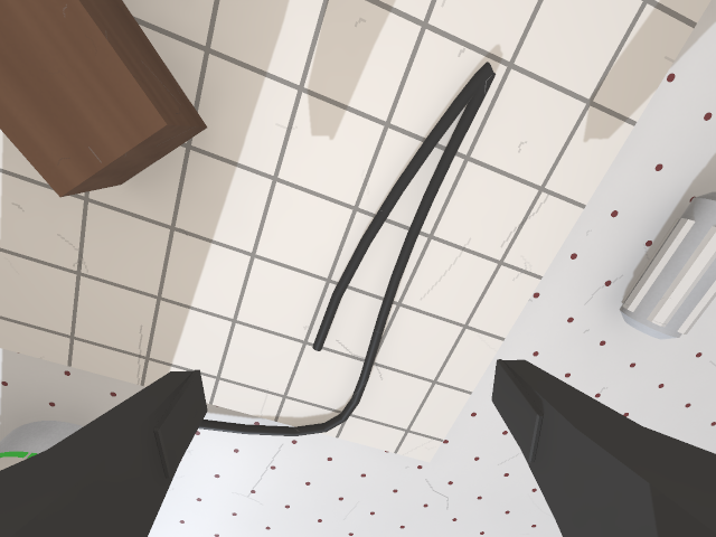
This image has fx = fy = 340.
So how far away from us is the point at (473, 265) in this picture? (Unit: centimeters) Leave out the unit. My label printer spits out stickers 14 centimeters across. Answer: 11.9
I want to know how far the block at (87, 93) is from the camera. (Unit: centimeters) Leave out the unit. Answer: 7.7
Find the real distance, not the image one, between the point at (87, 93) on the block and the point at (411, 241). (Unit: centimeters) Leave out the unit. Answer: 9
